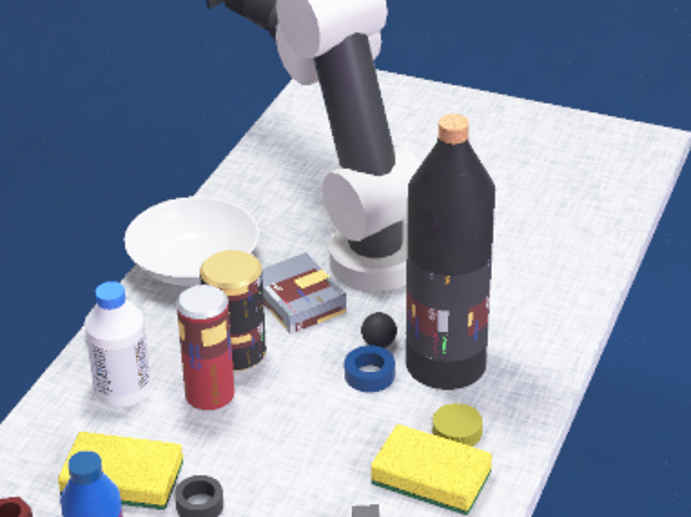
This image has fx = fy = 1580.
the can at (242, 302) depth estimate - 5 feet
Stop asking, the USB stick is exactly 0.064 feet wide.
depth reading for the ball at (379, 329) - 6 feet
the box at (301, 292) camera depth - 6 feet
